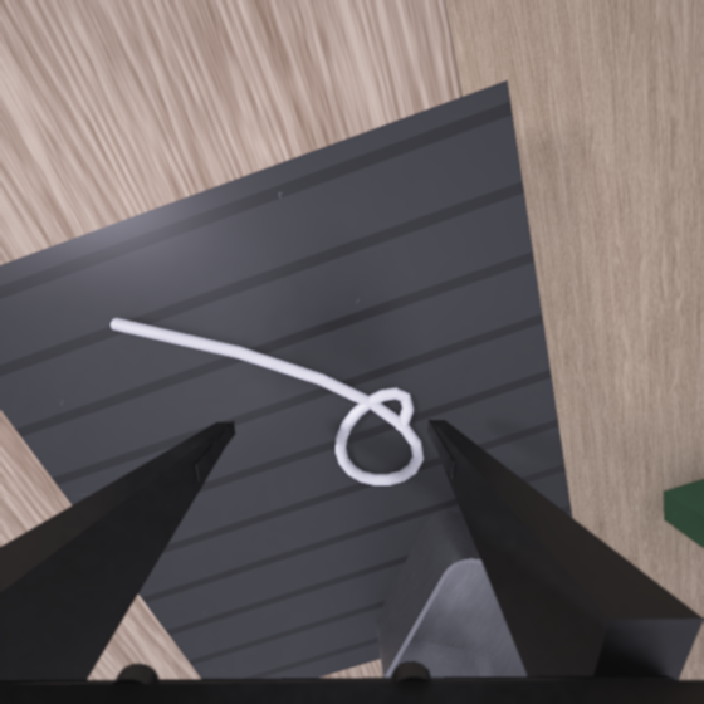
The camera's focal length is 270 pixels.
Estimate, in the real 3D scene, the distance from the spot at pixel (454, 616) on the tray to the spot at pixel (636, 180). A string stretched from the spot at pixel (454, 616) on the tray to the spot at pixel (636, 180) would measure 1200mm.
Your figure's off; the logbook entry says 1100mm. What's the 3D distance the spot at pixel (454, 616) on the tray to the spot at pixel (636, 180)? The direct distance between the spot at pixel (454, 616) on the tray and the spot at pixel (636, 180) works out to 1100mm.
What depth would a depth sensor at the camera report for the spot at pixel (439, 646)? The distance between the lens and the spot at pixel (439, 646) is 209mm.
